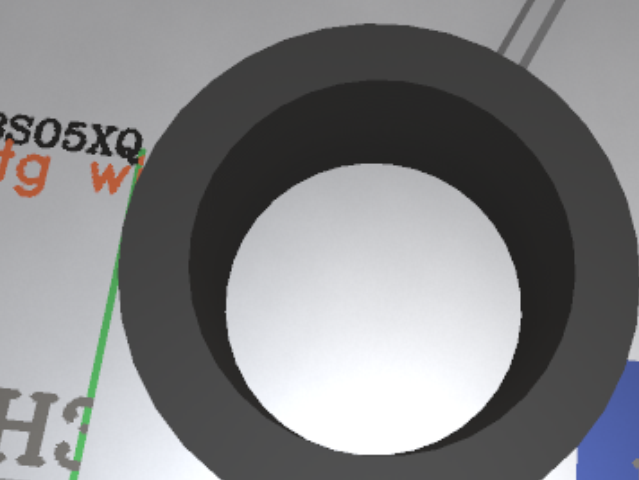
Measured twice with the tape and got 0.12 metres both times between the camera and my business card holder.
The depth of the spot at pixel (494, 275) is 0.2 metres.
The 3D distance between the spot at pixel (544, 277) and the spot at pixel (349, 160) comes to 0.06 metres.
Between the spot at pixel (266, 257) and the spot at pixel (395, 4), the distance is 0.08 metres.
